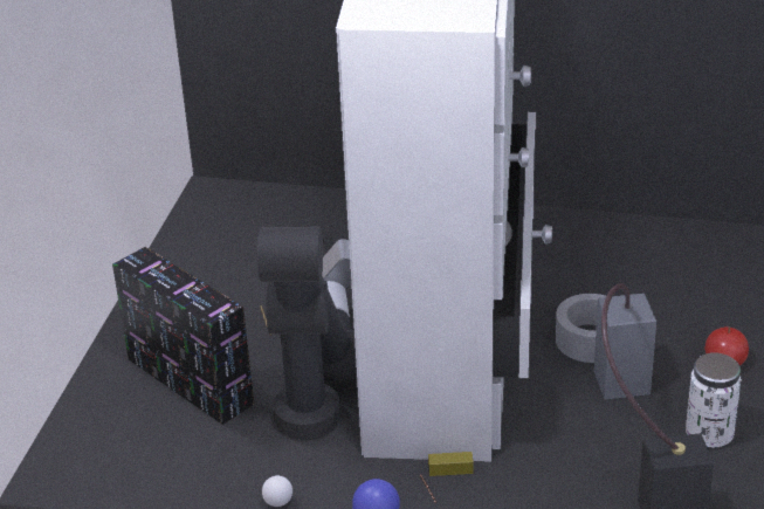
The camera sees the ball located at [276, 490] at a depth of 1.9 m.
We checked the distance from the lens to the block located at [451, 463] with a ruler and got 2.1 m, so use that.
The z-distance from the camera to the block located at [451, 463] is 2.1 m.
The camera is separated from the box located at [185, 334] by 2.2 m.
